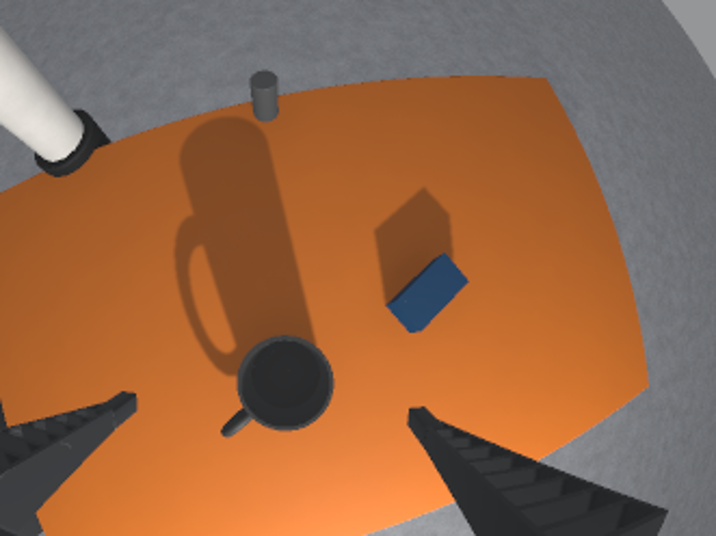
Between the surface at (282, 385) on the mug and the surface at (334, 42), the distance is 126.3 centimeters.
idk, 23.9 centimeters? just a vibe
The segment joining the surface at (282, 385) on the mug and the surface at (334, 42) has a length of 126.3 centimeters.
